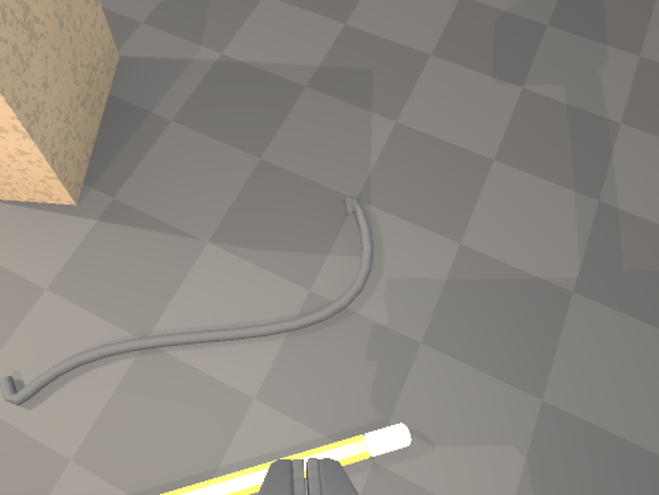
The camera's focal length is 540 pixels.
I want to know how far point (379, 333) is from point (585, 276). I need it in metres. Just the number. 0.085
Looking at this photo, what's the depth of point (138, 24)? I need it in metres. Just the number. 0.259
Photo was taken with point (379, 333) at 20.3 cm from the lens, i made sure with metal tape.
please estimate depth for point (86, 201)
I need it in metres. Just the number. 0.216
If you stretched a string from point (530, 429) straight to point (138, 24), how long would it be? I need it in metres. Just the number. 0.246
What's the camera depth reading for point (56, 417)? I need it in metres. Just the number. 0.18
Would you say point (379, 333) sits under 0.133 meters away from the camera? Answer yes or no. No.
